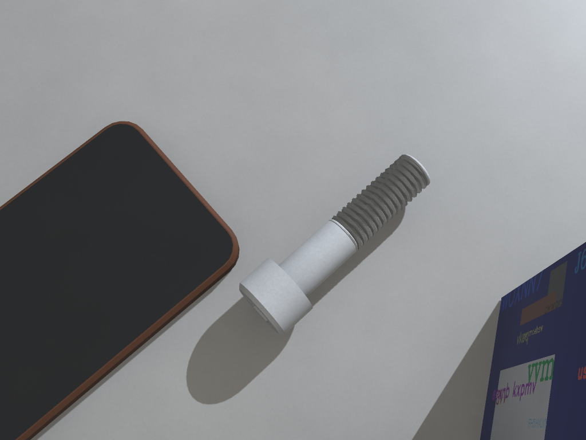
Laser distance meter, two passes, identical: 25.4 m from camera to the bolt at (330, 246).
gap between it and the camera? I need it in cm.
I think there's been a mix-up: it looks like 25.4 cm, not 25.4 m.
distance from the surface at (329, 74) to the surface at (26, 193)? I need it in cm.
~13.2 cm
